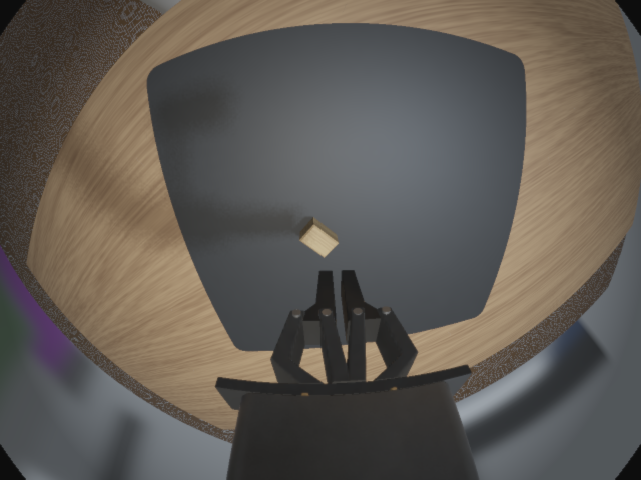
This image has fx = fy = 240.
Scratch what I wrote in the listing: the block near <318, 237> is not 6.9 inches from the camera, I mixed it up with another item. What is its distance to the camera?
8.9 inches
